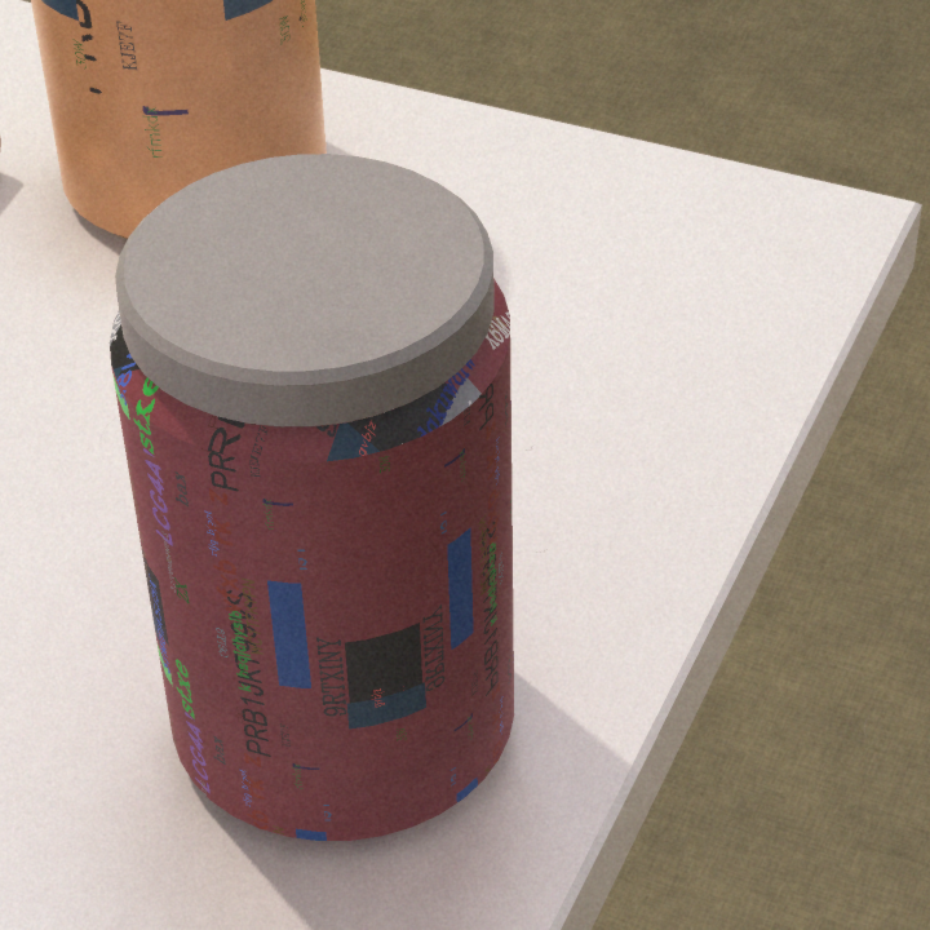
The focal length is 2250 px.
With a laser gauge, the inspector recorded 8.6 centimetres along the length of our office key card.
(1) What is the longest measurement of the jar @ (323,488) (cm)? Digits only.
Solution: 16.5
